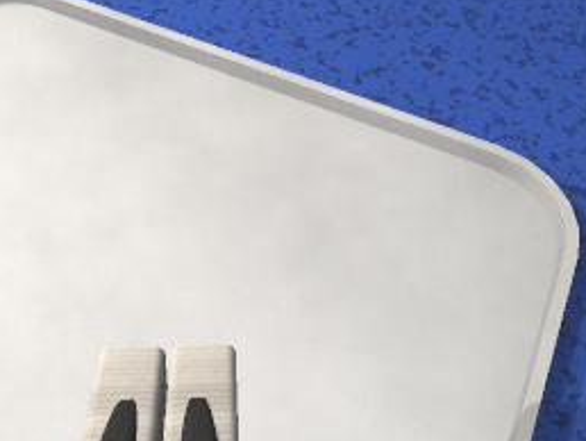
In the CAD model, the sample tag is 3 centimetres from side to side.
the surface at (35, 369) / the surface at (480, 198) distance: 16 centimetres.
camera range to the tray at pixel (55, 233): 28.3 centimetres.
